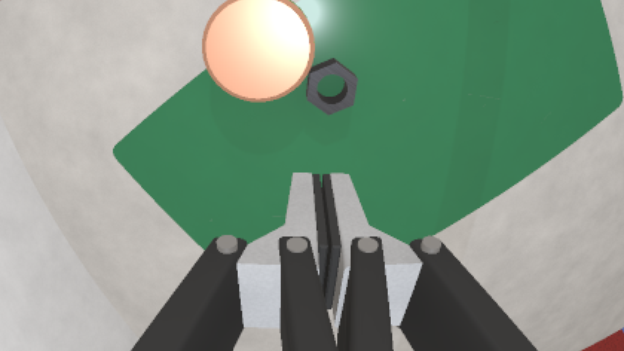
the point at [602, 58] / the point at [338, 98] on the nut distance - 11.9 inches
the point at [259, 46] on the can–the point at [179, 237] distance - 9.1 inches
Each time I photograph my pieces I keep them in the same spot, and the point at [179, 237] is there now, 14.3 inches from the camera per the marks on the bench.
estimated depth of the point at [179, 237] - 14.3 inches
